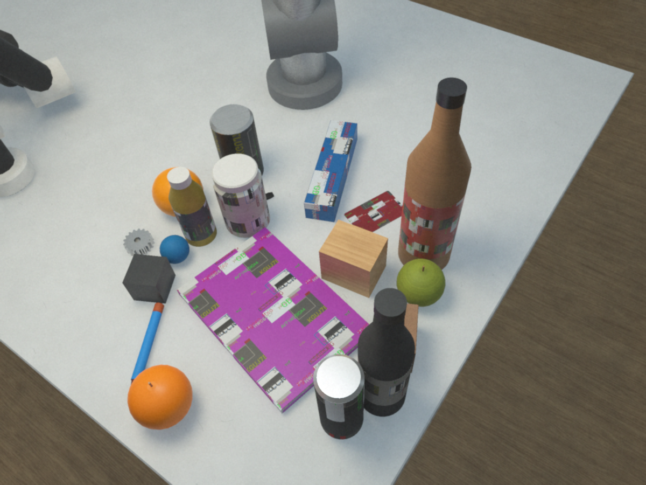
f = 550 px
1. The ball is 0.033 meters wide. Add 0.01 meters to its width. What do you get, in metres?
0.043 meters
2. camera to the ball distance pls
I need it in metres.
0.631 meters
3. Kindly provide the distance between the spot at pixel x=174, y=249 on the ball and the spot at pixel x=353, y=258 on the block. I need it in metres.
0.208 meters
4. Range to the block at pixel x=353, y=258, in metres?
0.582 meters
